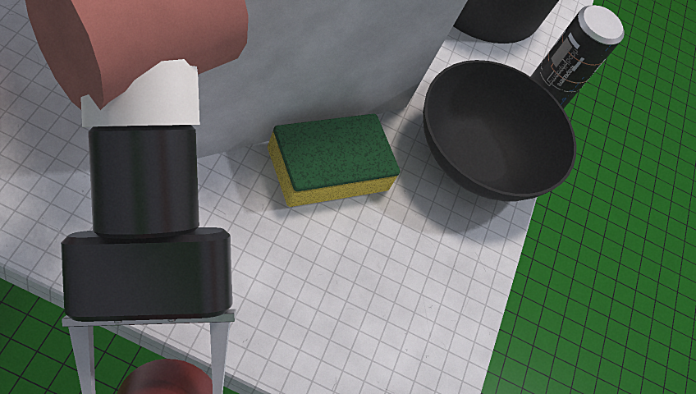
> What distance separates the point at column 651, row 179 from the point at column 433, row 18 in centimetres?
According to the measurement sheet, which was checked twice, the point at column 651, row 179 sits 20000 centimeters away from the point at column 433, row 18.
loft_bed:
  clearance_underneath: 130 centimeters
That 20000 centimeters doesn't fit this picture. I'd estimate 156.5 centimeters.
